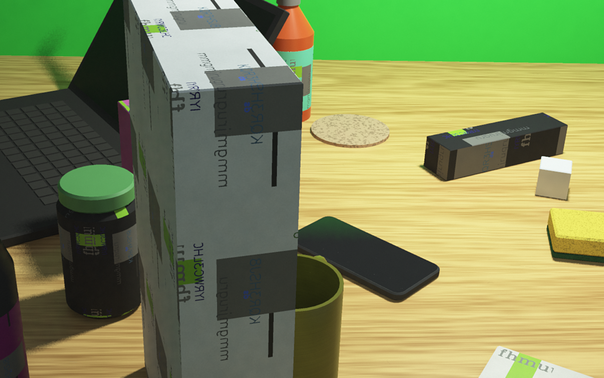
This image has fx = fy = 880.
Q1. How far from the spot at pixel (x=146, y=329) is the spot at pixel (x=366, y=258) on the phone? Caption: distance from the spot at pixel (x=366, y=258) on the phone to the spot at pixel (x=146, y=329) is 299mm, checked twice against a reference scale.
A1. 299mm

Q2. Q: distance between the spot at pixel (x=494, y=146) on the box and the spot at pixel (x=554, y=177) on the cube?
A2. About 97mm

